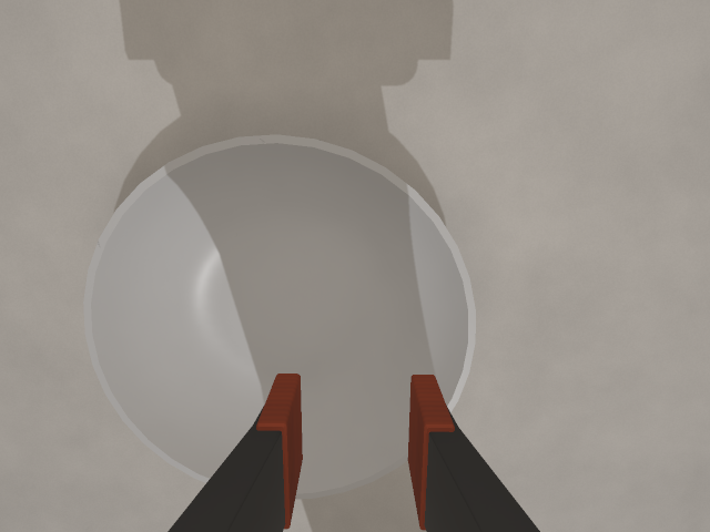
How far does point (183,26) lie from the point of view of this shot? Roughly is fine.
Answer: It's roughly 17 centimeters from the lens.
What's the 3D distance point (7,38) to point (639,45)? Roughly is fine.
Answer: About 27 centimeters, straight-line.
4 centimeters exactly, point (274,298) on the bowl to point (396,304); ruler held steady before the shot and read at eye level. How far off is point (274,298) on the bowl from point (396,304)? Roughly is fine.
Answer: No need to estimate: it's 4 centimeters.
